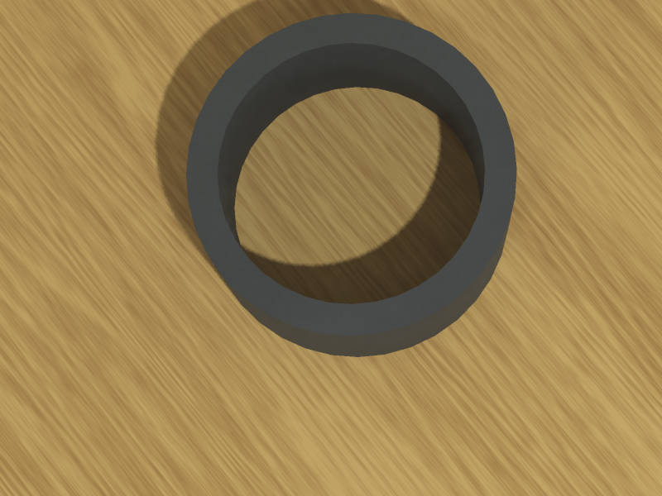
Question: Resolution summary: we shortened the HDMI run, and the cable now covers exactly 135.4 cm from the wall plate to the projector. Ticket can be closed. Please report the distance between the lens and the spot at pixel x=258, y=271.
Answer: 52.9 cm

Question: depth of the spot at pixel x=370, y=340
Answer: 53.6 cm

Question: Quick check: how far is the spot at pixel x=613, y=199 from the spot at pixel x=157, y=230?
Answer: 14.1 cm

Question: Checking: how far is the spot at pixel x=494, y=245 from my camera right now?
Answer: 52.7 cm

